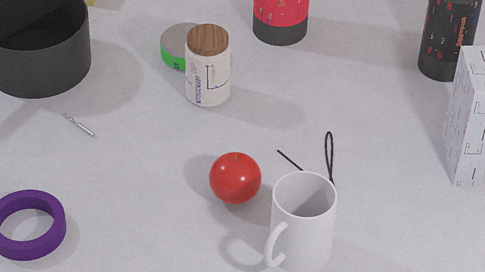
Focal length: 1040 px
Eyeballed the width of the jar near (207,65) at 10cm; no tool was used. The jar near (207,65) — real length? 12cm
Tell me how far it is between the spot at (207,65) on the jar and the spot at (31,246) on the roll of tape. 37cm
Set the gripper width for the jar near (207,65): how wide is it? 6cm
